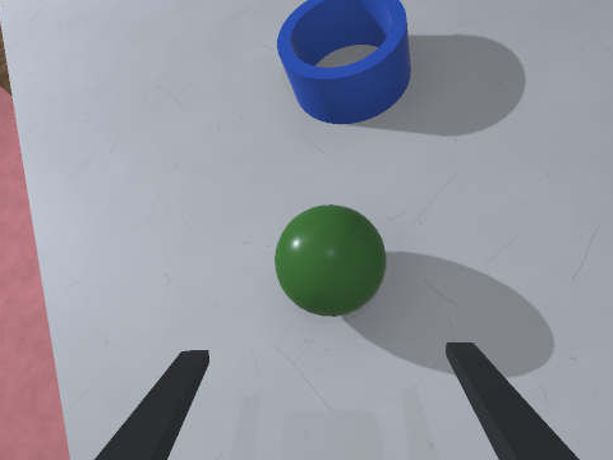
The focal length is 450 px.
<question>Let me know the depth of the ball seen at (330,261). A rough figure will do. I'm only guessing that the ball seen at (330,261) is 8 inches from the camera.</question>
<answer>Approx. 9 inches</answer>
